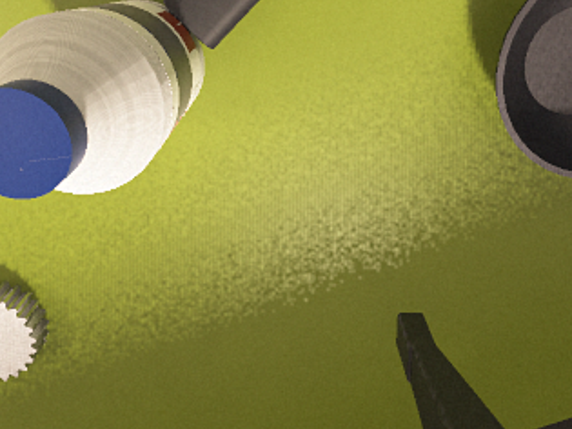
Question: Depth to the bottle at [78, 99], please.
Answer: ~16.5 cm

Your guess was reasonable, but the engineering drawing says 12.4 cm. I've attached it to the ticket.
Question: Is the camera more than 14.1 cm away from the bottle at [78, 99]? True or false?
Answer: false

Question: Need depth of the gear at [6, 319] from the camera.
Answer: ~24.2 cm

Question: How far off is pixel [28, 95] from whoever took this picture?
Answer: ~11 cm

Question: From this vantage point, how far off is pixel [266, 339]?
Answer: ~26.3 cm

